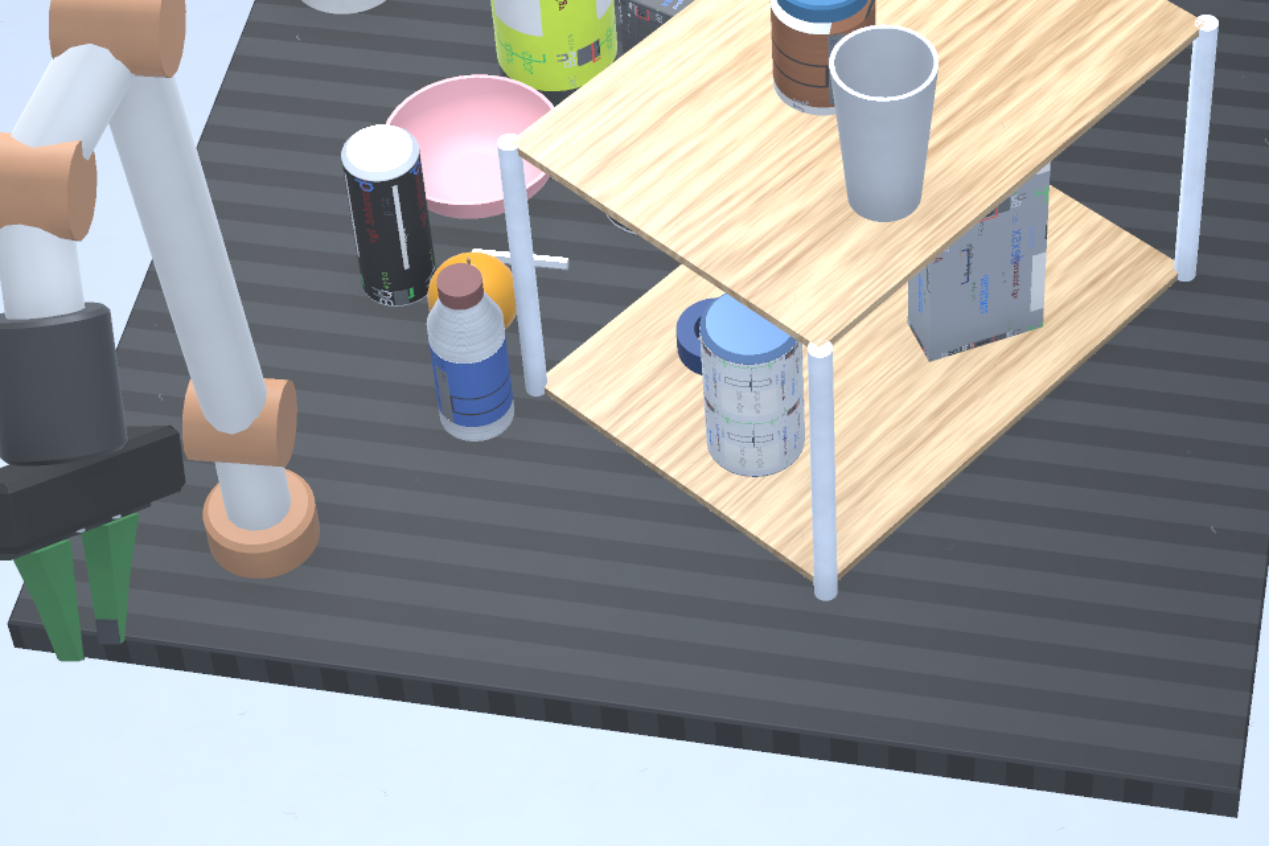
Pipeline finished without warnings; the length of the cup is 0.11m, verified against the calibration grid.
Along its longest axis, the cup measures 0.11m.
